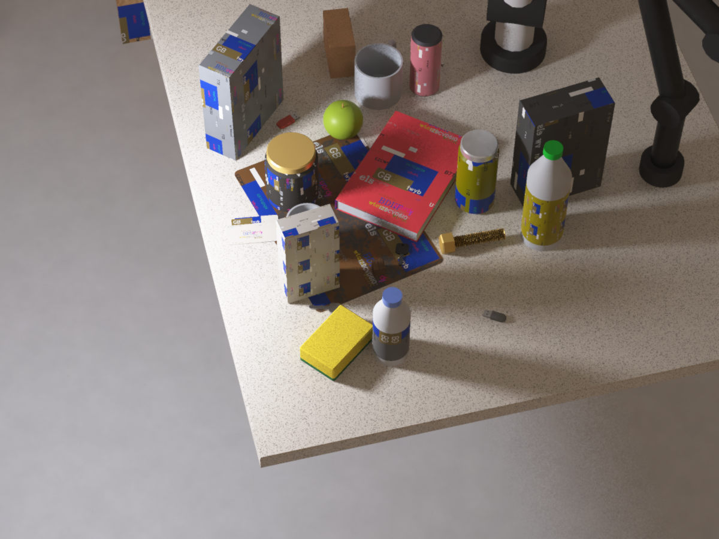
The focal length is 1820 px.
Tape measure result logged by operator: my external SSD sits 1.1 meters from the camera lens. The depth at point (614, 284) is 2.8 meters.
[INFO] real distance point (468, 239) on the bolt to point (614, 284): 0.2 meters.
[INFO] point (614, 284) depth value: 2.8 meters.
